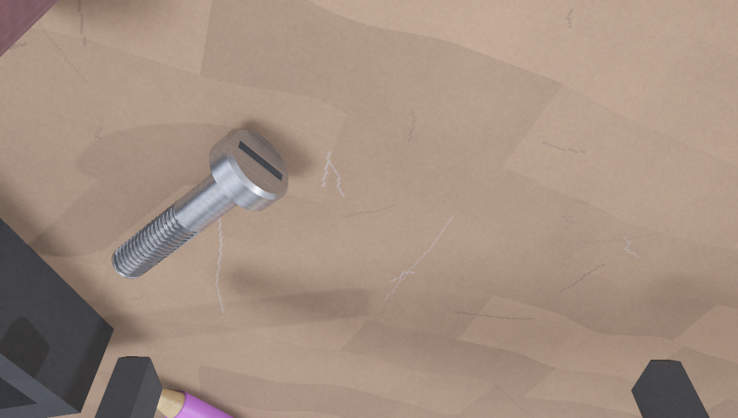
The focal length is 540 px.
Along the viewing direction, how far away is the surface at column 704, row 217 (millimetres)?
119 mm
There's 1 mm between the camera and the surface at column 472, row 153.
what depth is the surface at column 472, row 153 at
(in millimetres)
That 1 mm doesn't fit this picture. I'd estimate 107 mm.
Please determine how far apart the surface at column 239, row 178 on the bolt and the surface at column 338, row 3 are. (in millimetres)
33 mm
